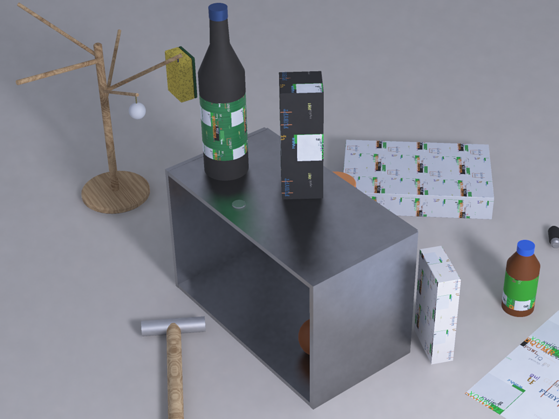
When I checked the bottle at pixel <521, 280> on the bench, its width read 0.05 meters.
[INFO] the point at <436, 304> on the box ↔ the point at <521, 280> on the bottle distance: 0.18 meters.
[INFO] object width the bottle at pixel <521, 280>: 0.05 meters.
